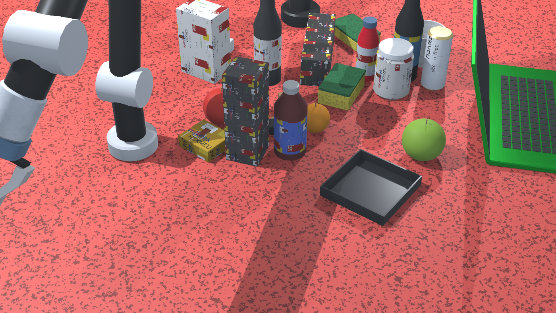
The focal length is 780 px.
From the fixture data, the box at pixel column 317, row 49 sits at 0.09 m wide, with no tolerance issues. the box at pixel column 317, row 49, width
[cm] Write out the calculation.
Actual size = 9.0 cm, as given
So the width is 9.0 cm.
